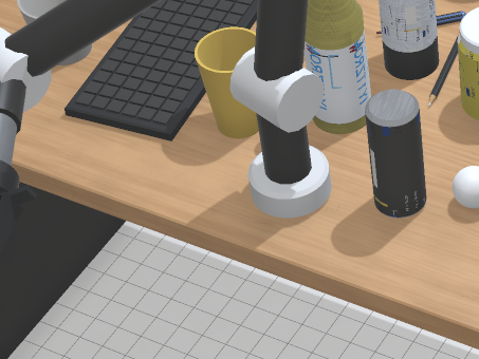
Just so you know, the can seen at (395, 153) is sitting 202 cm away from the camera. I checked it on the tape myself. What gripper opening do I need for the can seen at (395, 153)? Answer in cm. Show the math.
Depth = 202.0 cm (your figure)
Endpoints: (369, 155), (422, 151)
Size in pixels = sqrt((422 - 369)^2 + (155 - 151)^2) = 53 px
Focal length: about 2060 px
Physical size = depth * size in pixels / focal length = 202.0 * 53 / 2060 = 5.2 cm
